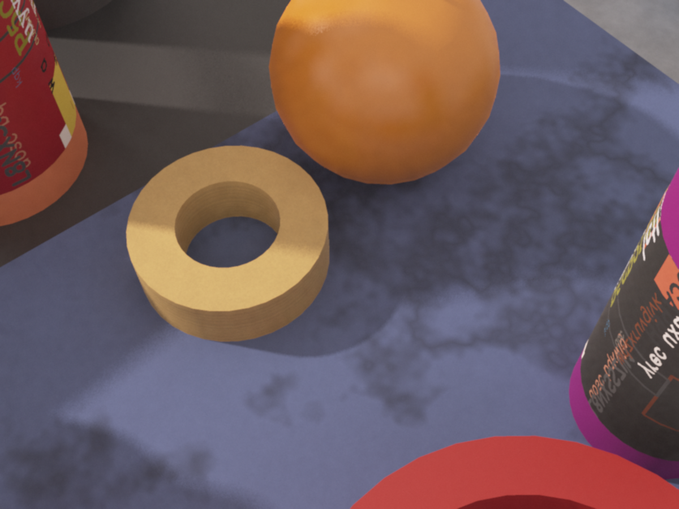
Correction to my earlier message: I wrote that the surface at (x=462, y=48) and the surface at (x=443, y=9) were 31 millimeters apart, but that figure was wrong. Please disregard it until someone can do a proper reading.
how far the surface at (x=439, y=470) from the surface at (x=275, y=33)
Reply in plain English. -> Roughly 143 millimeters.
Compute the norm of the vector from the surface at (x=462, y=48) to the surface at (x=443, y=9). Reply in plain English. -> Just about 12 millimeters.
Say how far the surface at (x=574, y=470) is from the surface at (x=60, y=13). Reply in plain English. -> Somewhere around 256 millimeters.
